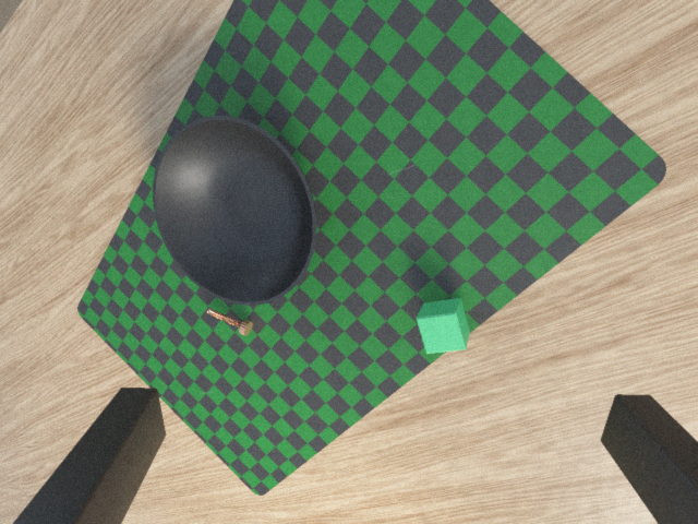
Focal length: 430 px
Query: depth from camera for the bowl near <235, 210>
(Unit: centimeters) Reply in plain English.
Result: The camera is separated from the bowl near <235, 210> by 38.2 cm.
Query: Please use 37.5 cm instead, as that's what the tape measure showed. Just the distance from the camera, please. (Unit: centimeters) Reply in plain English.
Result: The bowl near <235, 210> sits 37.5 cm from the camera.
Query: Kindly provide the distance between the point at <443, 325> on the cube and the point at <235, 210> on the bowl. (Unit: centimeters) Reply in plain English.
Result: A string stretched from the point at <443, 325> on the cube to the point at <235, 210> on the bowl would measure 19.9 cm.
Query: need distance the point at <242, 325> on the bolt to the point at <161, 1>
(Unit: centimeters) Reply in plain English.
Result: The 3D distance between the point at <242, 325> on the bolt and the point at <161, 1> comes to 27.6 cm.
